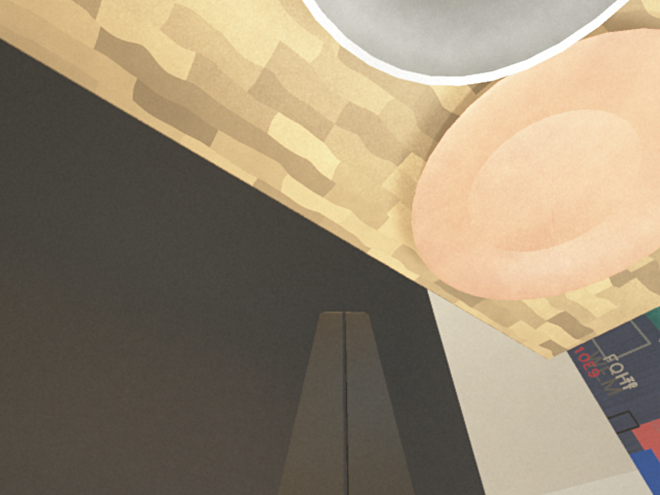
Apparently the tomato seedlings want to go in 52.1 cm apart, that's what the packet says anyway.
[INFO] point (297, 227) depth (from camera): 46.4 cm
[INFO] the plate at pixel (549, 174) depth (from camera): 21.5 cm
